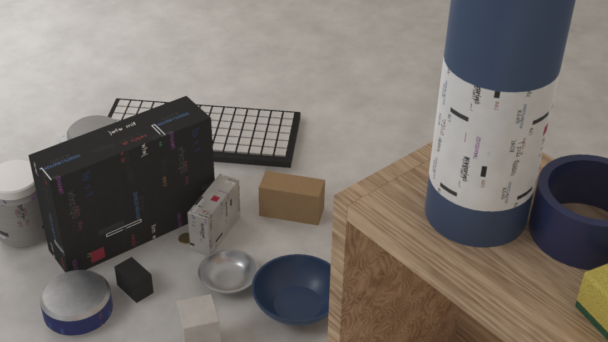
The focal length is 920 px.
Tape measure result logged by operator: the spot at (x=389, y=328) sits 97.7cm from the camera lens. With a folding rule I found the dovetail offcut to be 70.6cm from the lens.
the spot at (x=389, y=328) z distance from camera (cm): 97.7
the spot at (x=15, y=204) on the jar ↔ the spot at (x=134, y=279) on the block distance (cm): 18.9
